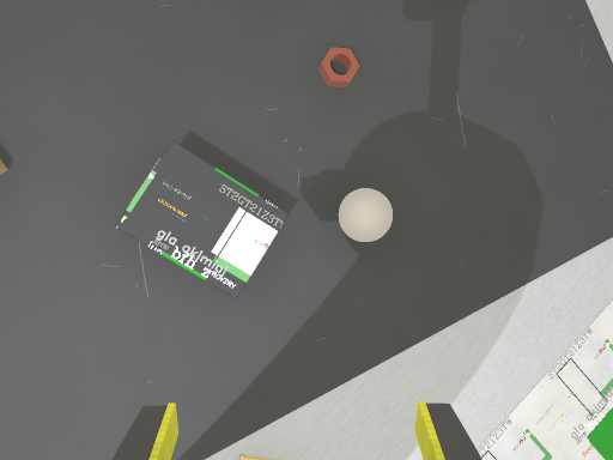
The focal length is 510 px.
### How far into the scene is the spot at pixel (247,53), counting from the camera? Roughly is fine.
~39 cm

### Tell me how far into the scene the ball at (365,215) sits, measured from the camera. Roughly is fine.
~36 cm

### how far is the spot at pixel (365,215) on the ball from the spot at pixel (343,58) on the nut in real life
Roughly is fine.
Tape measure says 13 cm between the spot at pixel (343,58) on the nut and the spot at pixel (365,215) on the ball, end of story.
13 cm

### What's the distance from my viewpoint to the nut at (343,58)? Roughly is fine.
~40 cm

